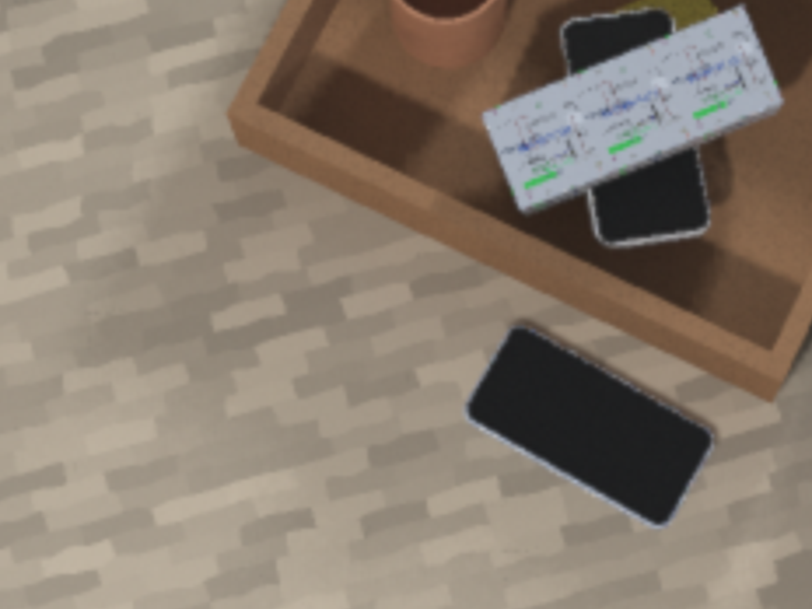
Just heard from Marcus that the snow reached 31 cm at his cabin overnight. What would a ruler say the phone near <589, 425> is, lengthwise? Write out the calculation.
Depth ≈ 170.6 cm
Endpoints: (488, 368), (692, 485)
Size in pixels = √((692 - 488)² + (485 - 368)²) = 235 px
Focal length ≈ 2730 px
True size = depth · size in pixels / focal length = 170.6 · 235 / 2730 = 14.7 cm
